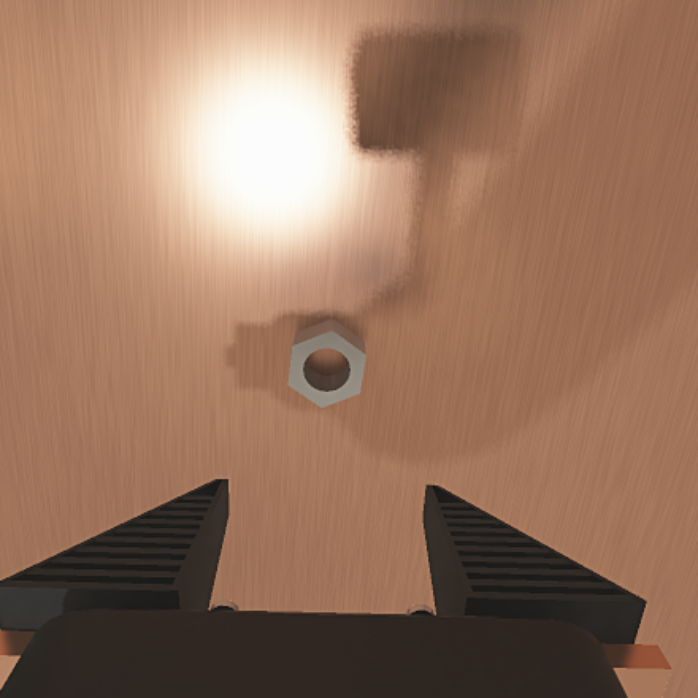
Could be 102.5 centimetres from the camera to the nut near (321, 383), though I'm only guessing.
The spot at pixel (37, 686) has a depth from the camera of 8 centimetres.
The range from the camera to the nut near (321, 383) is 25.2 centimetres.
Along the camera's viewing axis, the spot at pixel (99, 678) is 8.1 centimetres out.
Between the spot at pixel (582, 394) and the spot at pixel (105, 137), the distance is 24.1 centimetres.
